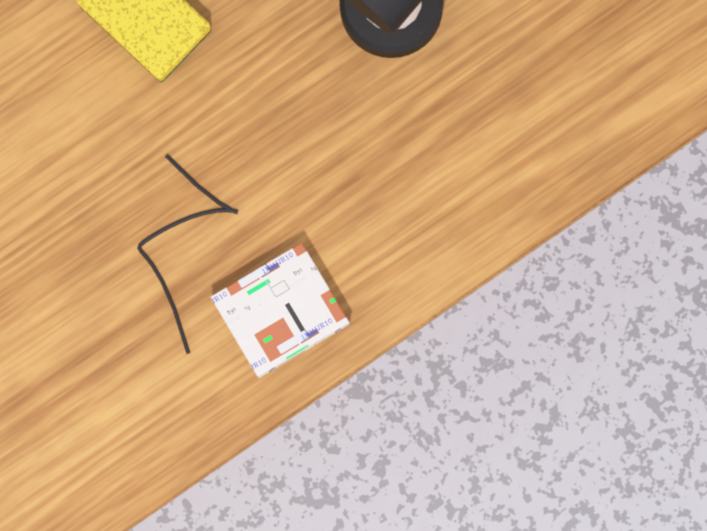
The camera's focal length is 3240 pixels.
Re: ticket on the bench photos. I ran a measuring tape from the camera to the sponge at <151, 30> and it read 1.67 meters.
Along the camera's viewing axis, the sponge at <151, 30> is 1.67 meters out.
